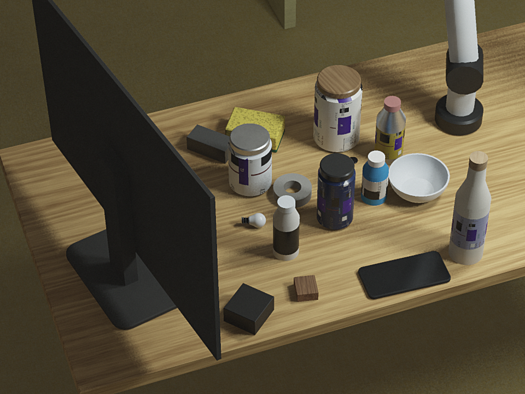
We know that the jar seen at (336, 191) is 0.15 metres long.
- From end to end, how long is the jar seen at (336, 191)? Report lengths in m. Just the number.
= 0.15
